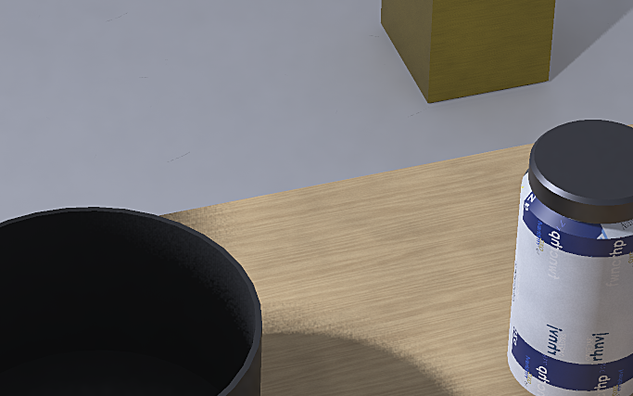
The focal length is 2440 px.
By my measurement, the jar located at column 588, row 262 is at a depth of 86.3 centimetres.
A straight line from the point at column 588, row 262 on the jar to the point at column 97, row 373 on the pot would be 19.3 centimetres long.
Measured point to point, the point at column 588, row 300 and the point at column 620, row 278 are 1.4 centimetres apart.
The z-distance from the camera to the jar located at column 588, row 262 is 86.3 centimetres.
